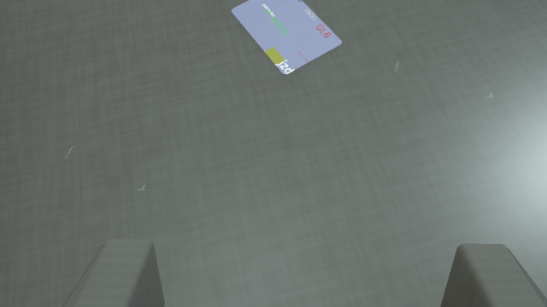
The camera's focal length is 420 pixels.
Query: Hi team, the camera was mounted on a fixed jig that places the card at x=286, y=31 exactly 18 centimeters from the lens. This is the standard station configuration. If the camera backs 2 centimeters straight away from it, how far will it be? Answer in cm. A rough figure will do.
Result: 20 centimeters.
